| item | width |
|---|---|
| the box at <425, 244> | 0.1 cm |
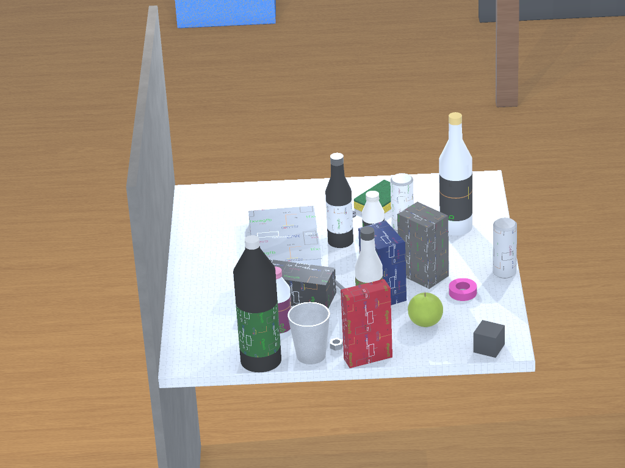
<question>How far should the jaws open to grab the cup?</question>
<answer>0.08 m</answer>
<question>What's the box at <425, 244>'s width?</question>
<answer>Roughly 0.1 m. The 0.1 cm figure must have the wrong number or unit.</answer>
